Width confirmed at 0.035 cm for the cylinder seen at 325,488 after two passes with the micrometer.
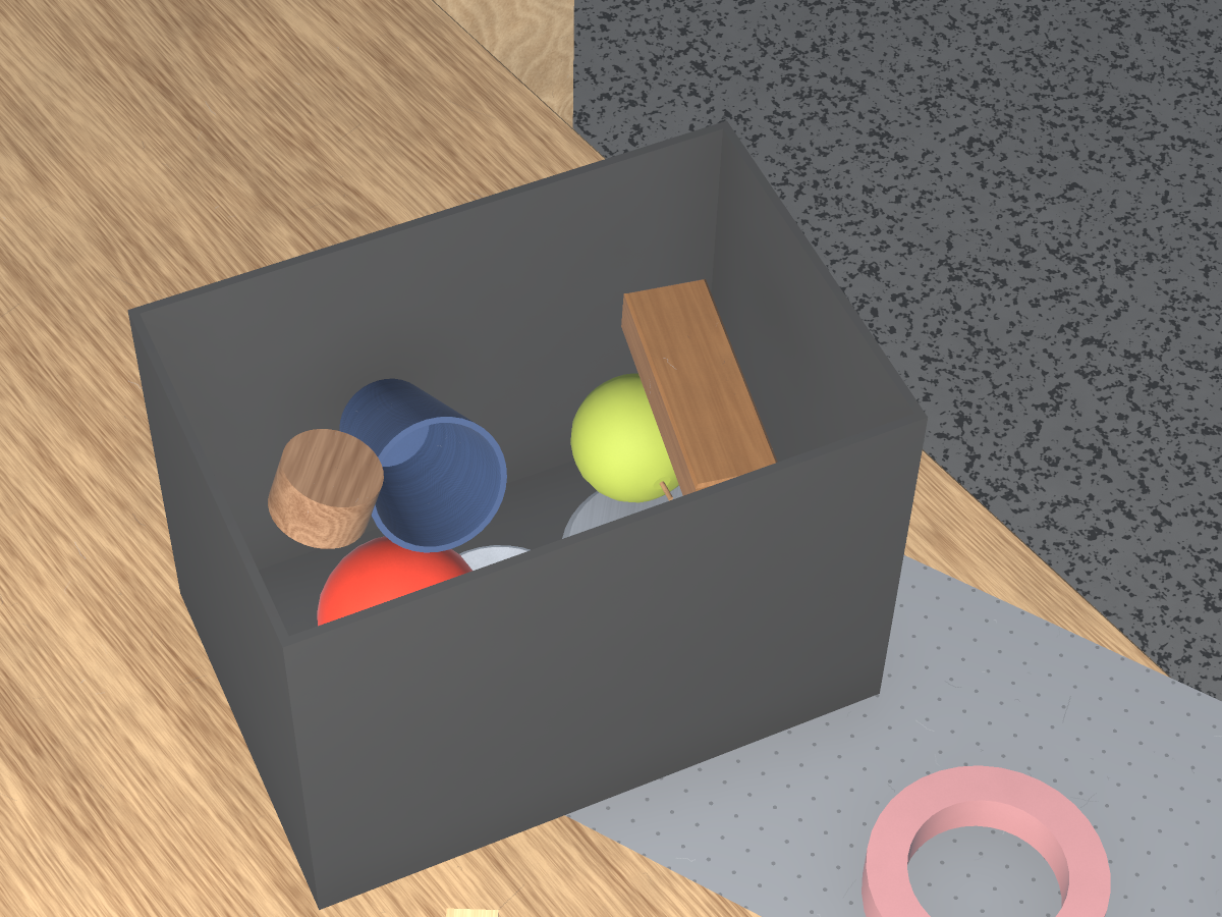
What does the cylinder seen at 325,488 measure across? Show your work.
0.035 cm can't be right, so I'll go by the picture.
Depth ≈ 120.5 cm
Endpoints: (276, 472), (374, 505)
Apparent size = √((374 - 276)² + (505 - 472)²) = 103 px
Focal length ≈ 2690 px
Real size = depth × apparent size / focal length = 120.5 × 103 / 2690 = 4.6 cm
